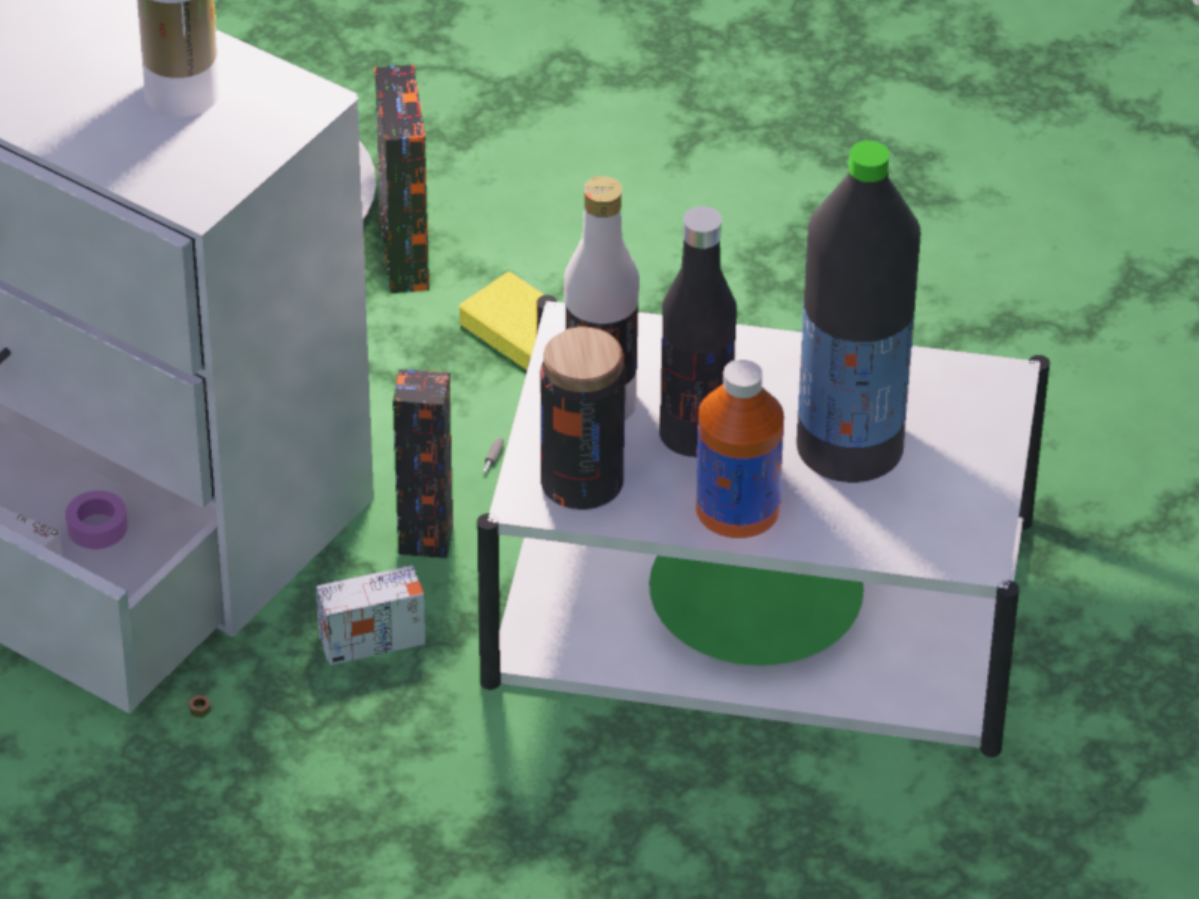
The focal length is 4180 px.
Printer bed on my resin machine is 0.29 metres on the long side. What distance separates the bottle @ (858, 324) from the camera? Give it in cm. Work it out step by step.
Actual size ≈ 8.7 cm
Edges: (803, 308), (914, 314)
Size in the image = √((914 - 803)² + (314 - 308)²) = 111 px
Depth = focal length · actual size / size in the image = 4180 · 8.7 / 111 = 327.6 cm
